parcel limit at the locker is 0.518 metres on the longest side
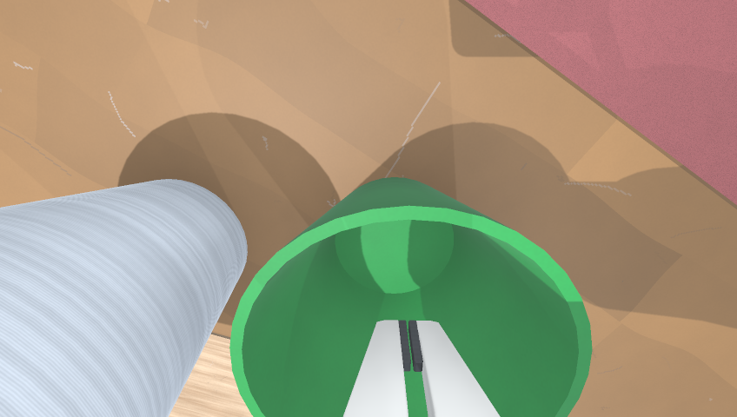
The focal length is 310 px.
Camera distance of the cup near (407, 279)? About 0.153 metres.
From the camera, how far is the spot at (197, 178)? About 0.144 metres.
